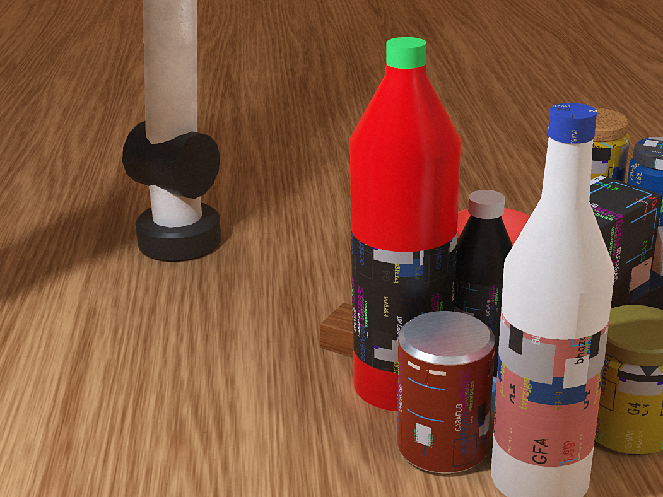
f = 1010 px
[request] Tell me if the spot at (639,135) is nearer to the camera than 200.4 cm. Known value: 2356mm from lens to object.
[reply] no
